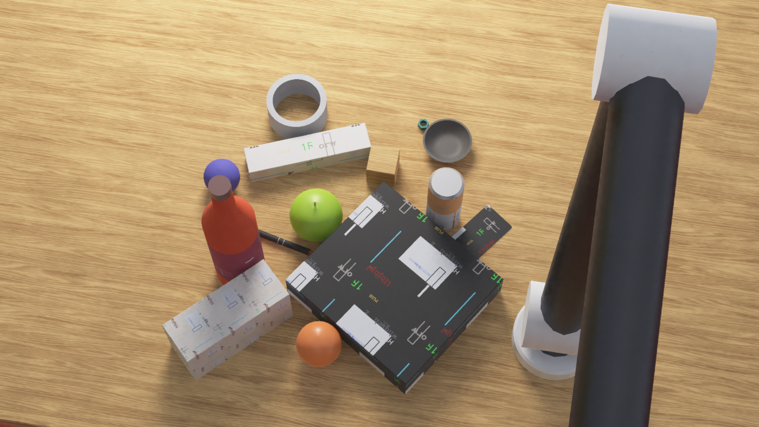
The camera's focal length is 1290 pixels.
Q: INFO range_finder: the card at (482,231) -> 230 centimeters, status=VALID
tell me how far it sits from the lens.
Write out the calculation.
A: Distance: about 230.0 cm (from the question)
So the depth is 230.0 cm.
